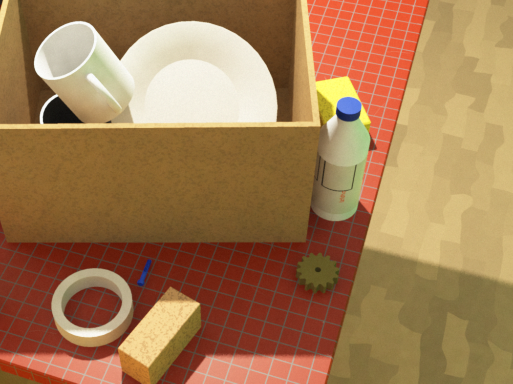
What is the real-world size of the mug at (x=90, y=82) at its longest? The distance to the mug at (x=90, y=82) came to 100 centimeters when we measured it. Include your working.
Distance = 100.0 cm (your figure)
Edges: (52, 33), (116, 115)
Apparent size = √((116 - 52)² + (115 - 33)²) = 104 px
Focal length ≈ 860 px
Physical size = distance · apparent size / focal length = 100.0 · 104 / 860 = 12.1 cm
